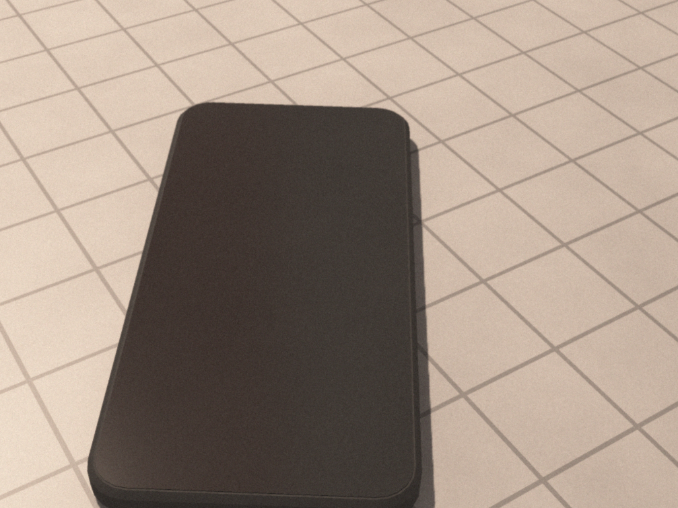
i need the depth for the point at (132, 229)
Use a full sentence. The distance between the lens and the point at (132, 229) is 29.6 centimetres.
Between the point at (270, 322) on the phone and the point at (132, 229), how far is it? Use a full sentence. As the crow flies, the point at (270, 322) on the phone to the point at (132, 229) is 6.3 centimetres.
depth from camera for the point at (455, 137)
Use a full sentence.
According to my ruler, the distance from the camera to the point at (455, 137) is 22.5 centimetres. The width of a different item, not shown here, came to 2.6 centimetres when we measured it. Measured from the camera, the point at (455, 137) is 22.5 centimetres away.
